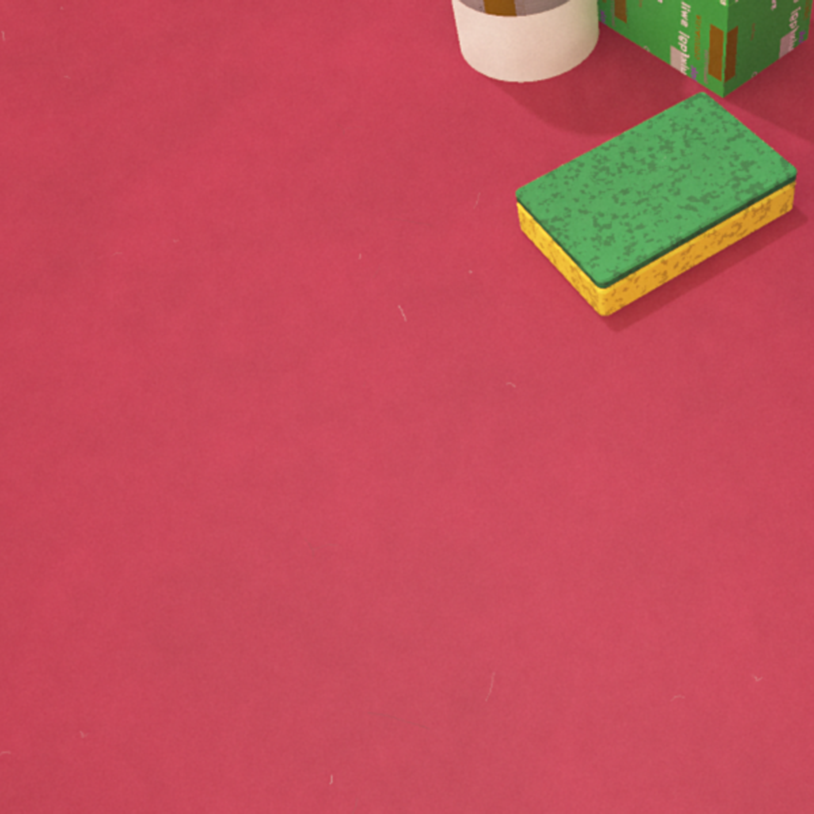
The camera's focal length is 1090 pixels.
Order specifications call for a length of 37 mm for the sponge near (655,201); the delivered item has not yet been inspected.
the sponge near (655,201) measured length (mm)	111
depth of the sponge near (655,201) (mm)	480
